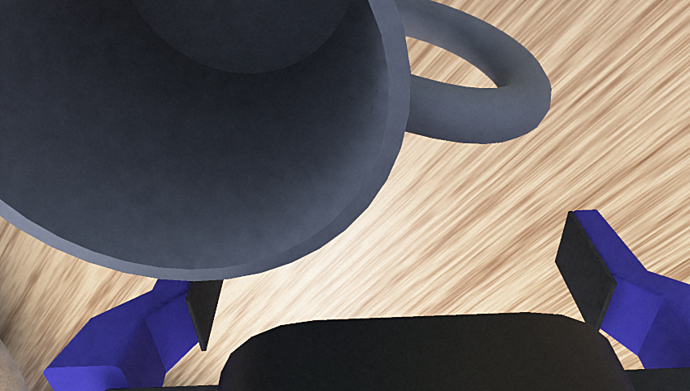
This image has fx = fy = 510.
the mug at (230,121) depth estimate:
13.3 centimeters.
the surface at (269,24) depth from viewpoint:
14.7 centimeters.
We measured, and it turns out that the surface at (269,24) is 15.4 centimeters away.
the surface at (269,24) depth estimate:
15.4 centimeters.
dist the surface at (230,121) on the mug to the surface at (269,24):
3.6 centimeters.
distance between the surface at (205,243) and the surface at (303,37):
8.2 centimeters.
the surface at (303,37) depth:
15.7 centimeters.
